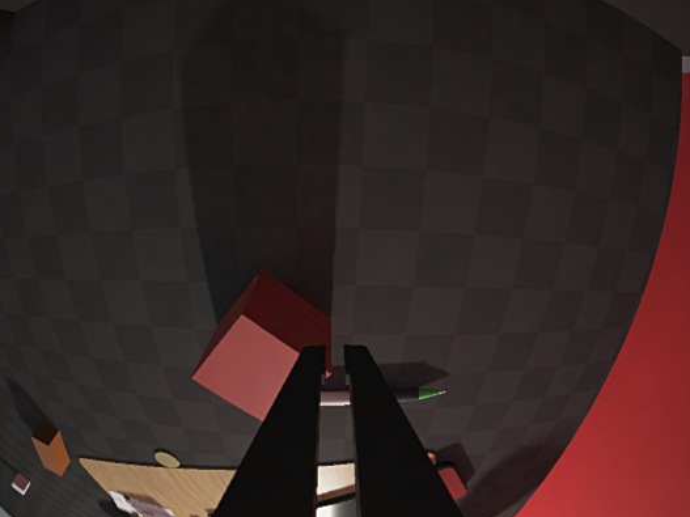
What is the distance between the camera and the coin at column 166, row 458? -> 0.25 meters
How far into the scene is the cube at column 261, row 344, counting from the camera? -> 0.149 meters
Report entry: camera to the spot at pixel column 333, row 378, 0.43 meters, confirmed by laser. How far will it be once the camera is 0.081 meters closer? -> 0.349 meters
